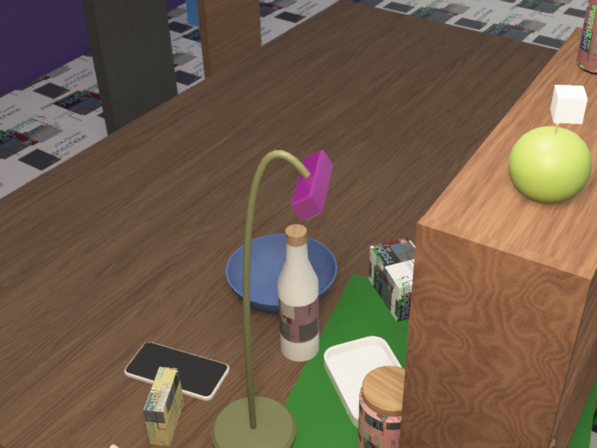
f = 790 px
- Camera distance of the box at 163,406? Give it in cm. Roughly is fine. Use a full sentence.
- Relative to the camera, the box at 163,406 sits at a depth of 106 centimetres.
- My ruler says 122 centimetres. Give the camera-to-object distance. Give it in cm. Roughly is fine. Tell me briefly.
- The camera depth at the box at 163,406 is 122 centimetres.
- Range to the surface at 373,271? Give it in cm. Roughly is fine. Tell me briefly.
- The surface at 373,271 is at a depth of 153 centimetres.
